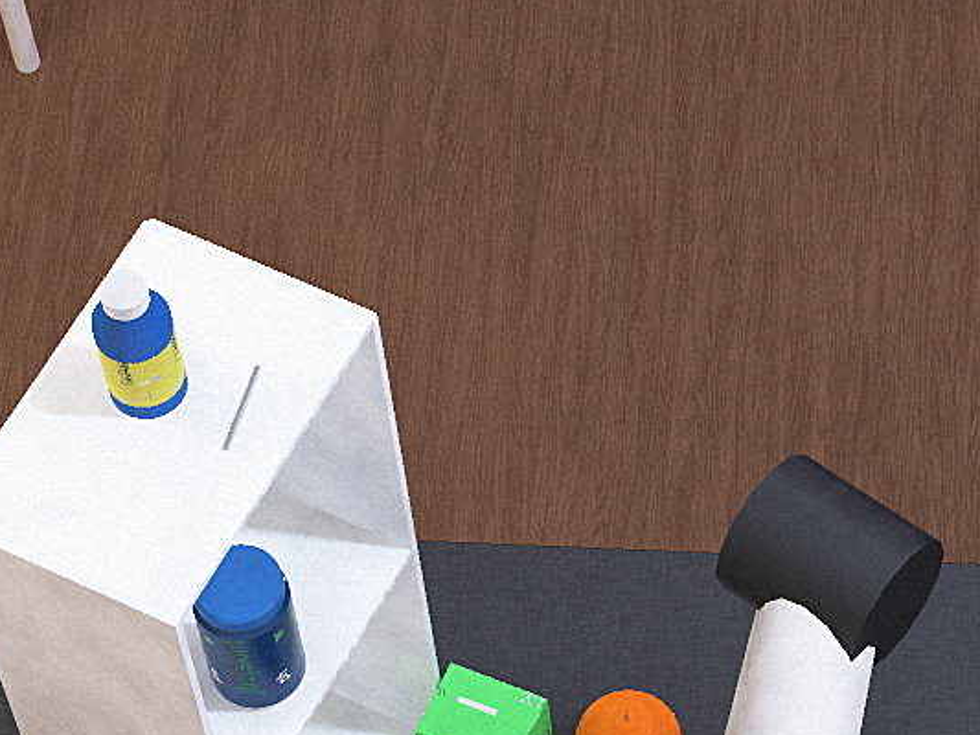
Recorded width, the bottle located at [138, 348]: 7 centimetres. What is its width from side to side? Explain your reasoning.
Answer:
Real size = 7.0 cm (given)
Answer: 7.0 cm
